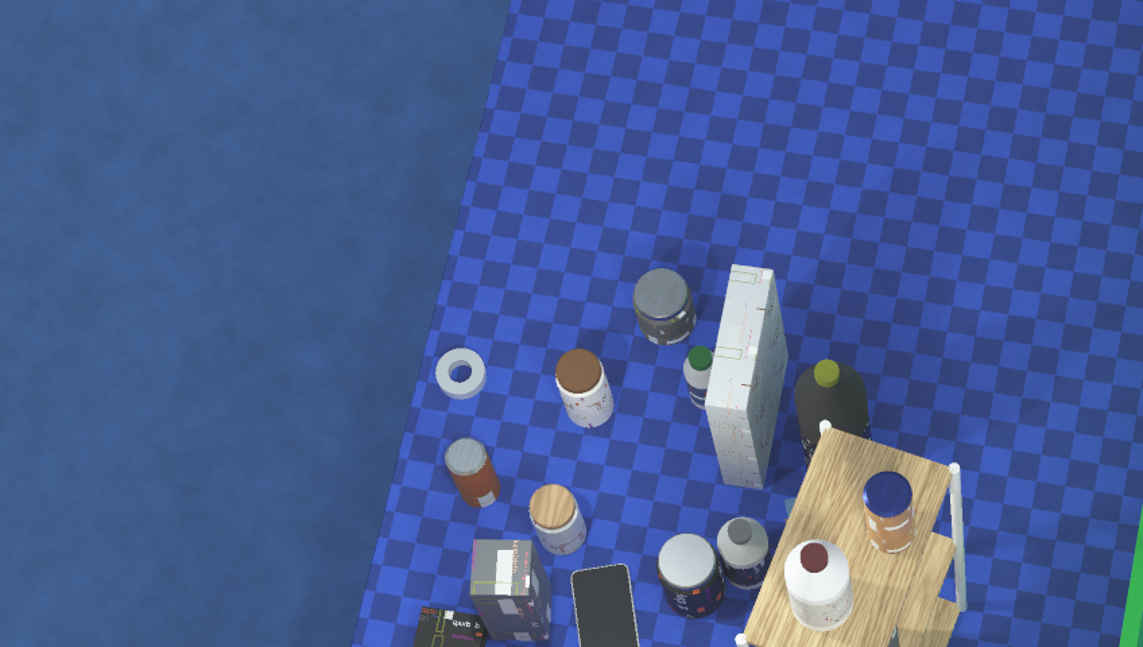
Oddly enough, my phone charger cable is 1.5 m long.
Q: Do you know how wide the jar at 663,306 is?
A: 0.07 m
